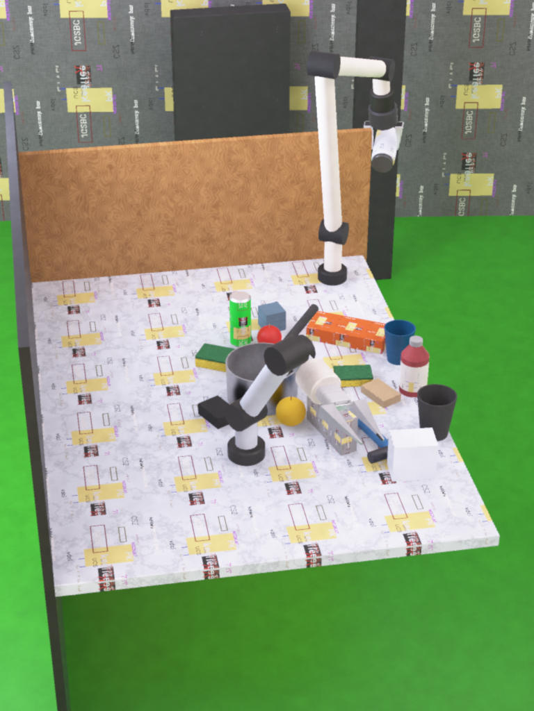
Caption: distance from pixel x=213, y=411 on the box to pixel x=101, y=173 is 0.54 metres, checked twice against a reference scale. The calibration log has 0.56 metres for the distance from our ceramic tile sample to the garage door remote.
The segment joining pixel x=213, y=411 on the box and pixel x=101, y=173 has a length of 0.54 metres.
